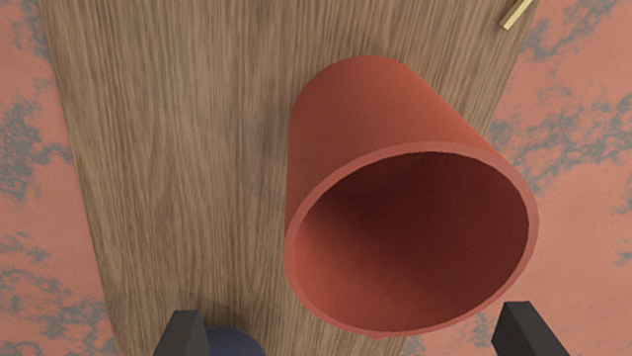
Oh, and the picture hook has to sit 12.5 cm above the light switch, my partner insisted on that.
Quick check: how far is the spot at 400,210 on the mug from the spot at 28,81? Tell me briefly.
Somewhere around 19.7 cm.
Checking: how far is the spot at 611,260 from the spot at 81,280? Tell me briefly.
About 37 cm.
